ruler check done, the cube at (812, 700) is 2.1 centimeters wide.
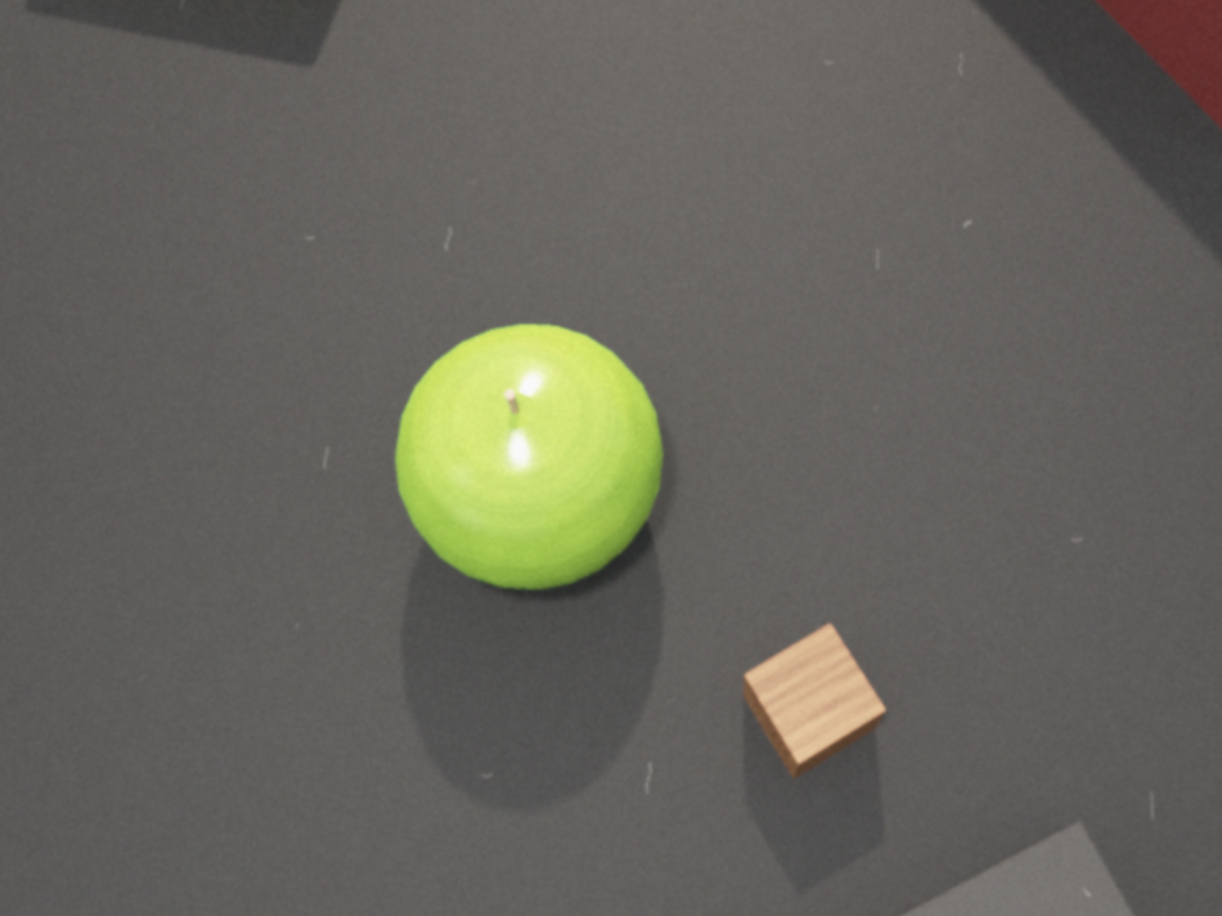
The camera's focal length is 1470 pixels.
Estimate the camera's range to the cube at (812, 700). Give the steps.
True size = 2.1 cm (given)
Endpoints: (764, 730), (859, 672)
Size in the image = √((859 − 764)² + (730 − 672)²) = 111 px
Distance from the camera = focal length × true size ÷ size in the image = 1470 × 2.1 ÷ 111 = 27.8 cm
